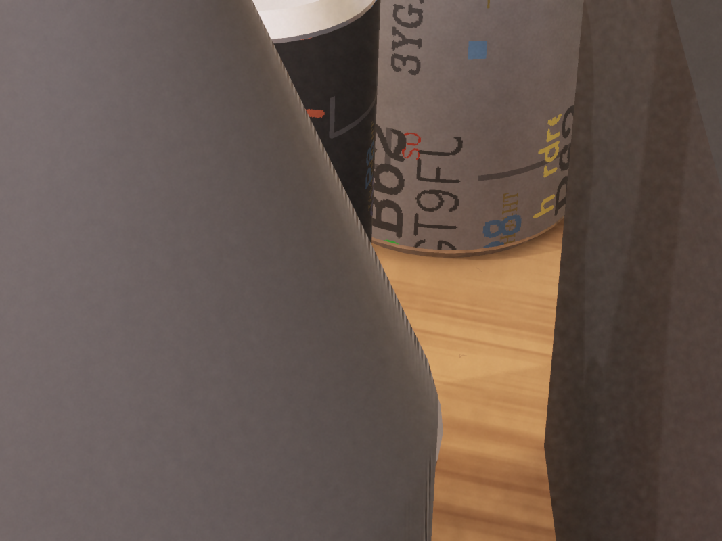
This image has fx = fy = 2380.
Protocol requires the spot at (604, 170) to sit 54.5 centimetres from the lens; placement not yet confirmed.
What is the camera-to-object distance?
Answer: 45.8 centimetres
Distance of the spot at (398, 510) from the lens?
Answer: 24.5 centimetres
